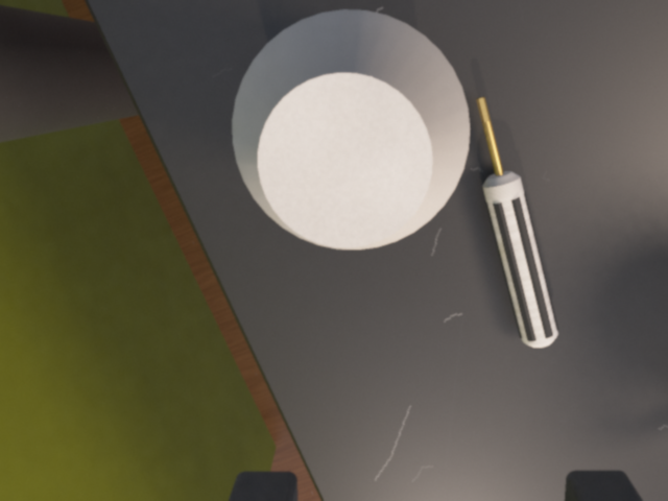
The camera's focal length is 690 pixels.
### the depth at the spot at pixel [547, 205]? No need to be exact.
12 inches

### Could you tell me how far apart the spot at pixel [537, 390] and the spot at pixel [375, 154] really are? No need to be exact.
9 inches

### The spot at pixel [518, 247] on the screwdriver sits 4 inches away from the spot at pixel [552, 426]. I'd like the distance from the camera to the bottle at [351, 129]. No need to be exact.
5 inches

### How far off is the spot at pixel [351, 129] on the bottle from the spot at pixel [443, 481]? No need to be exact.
11 inches

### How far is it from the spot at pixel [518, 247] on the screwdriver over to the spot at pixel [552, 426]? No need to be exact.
4 inches

